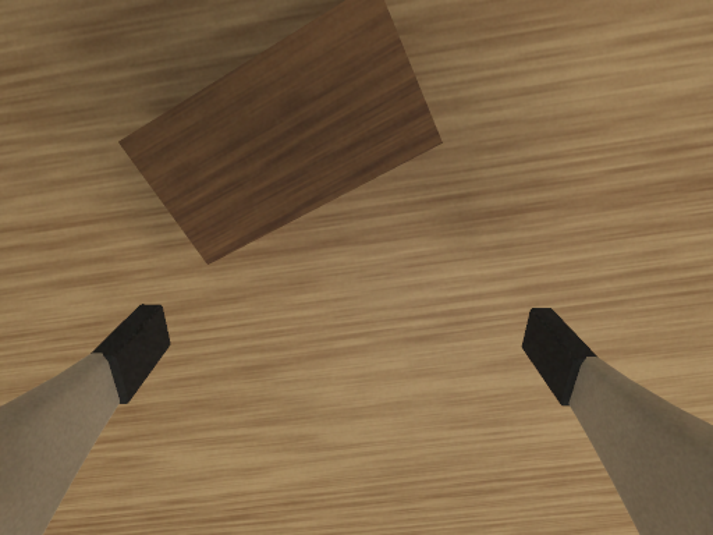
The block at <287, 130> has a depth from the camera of 10 centimetres.
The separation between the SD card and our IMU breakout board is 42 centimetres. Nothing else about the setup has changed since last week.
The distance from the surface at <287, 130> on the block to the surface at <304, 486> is 18 centimetres.
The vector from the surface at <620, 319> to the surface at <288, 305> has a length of 14 centimetres.
